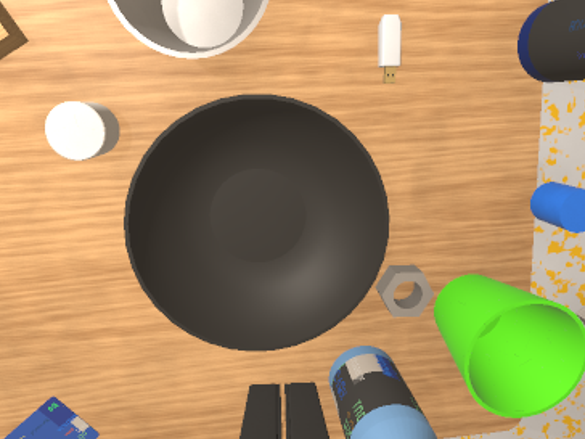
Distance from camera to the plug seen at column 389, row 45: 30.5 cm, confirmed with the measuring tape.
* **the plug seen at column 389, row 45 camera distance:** 30.5 cm
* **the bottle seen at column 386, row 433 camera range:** 27 cm
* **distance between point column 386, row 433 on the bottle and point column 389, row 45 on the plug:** 23 cm
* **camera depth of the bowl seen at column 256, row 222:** 32.9 cm
